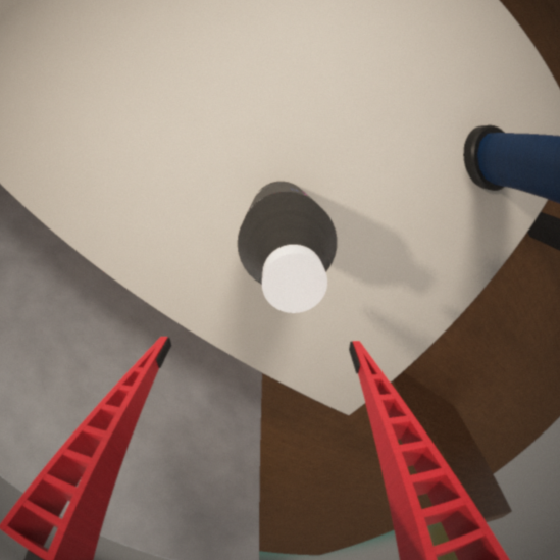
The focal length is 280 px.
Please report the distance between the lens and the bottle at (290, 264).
4.8 in

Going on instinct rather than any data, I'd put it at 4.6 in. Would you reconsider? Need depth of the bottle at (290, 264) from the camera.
4.8 in

